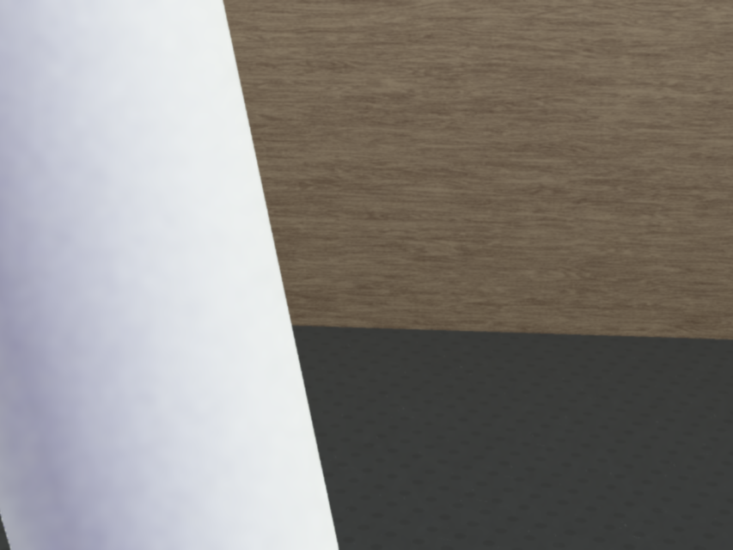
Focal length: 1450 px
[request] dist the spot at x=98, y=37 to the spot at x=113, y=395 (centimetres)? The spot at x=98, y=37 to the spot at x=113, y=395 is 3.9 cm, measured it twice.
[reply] 3.9 centimetres
